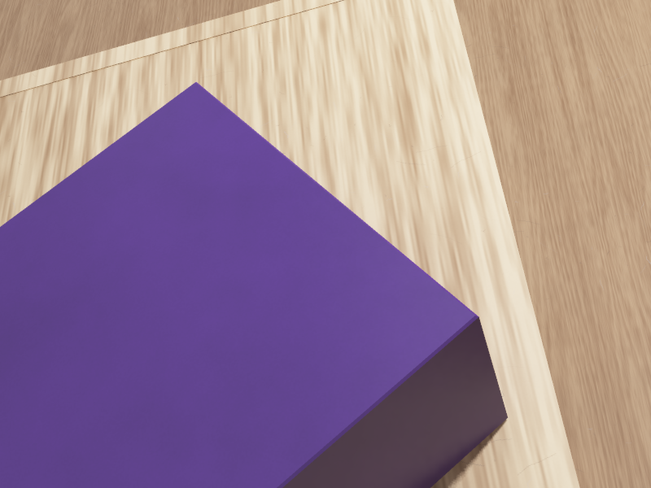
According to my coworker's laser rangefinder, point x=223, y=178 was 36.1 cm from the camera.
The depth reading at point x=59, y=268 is 35.7 cm.
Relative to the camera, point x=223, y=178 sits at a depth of 36.1 cm.
